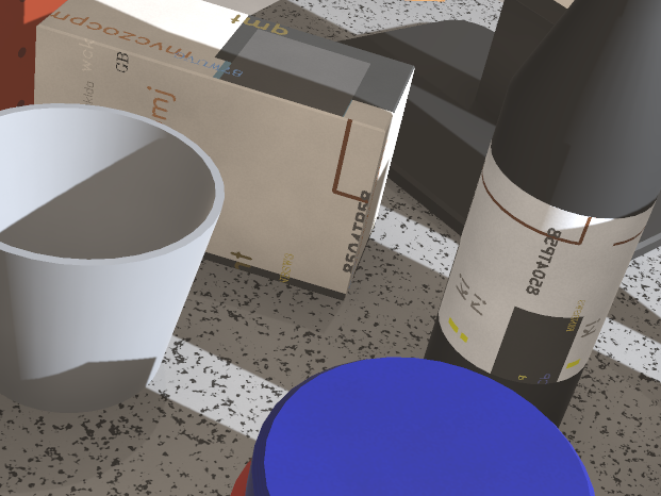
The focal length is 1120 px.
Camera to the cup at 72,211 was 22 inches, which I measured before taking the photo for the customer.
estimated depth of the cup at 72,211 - 22 inches
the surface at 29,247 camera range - 22 inches
